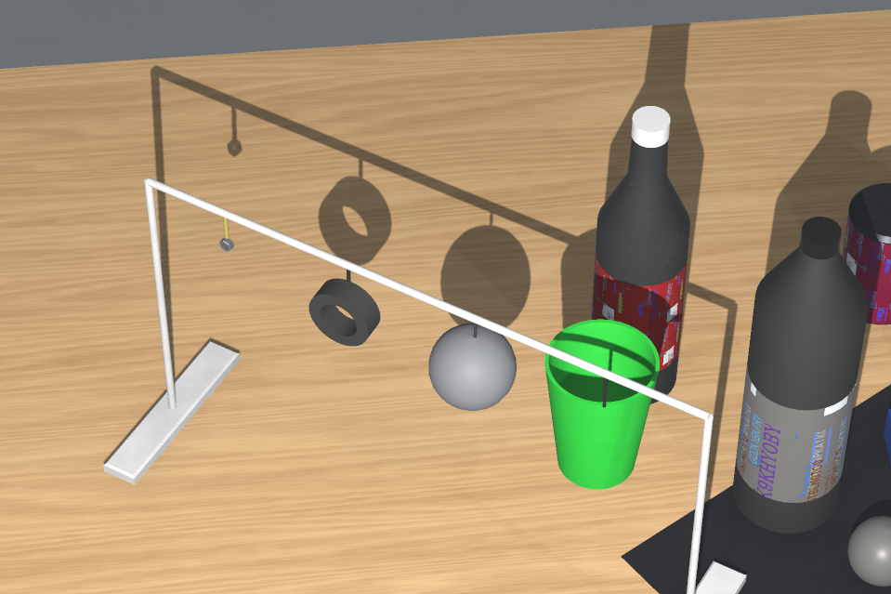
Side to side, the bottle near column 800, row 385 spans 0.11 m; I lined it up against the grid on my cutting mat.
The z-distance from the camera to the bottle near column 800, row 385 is 2.81 m.
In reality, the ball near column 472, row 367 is 0.08 m wide.
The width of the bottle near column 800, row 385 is 0.11 m.
